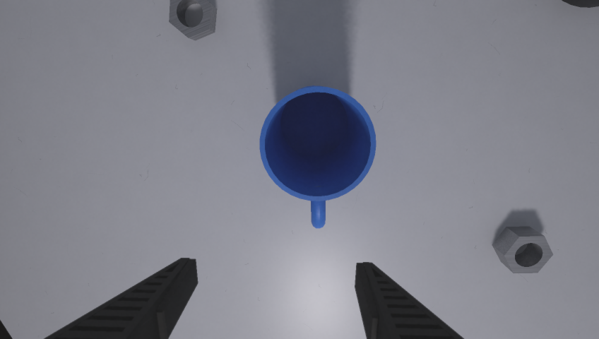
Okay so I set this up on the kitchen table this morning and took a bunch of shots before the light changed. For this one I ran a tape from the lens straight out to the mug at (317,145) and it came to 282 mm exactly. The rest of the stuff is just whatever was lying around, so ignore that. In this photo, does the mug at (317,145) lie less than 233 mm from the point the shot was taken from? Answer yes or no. no
